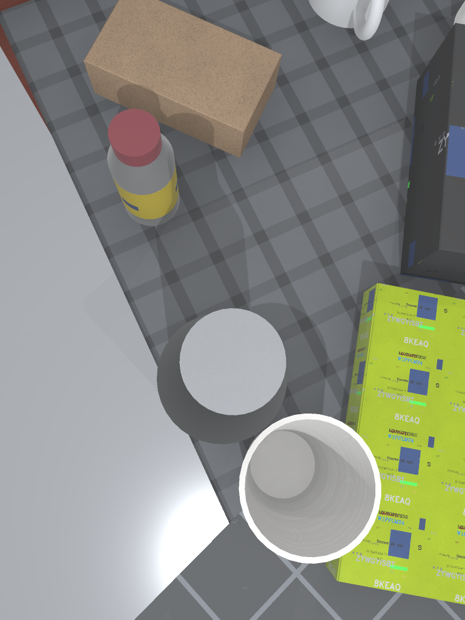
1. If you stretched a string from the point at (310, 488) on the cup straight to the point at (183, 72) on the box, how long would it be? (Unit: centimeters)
30.7
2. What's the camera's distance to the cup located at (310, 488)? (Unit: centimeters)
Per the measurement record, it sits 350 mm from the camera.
35
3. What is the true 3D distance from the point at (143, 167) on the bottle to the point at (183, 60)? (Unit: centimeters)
11.5
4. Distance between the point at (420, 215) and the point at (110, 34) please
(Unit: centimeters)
25.9
